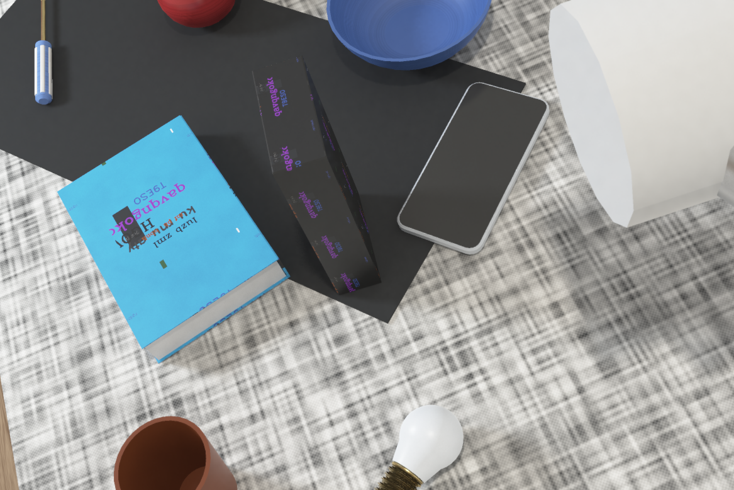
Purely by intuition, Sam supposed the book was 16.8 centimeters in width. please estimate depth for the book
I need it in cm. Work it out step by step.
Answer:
True span: about 12.2 cm
Edges: (104, 279), (234, 194)
Apparent span = sqrt((234 - 104)^2 + (279 - 194)^2) = 155 px
Focal length: about 910 px
Depth = focal length * true span / apparent span = 910 * 12.2 / 155 = 71.6 cm
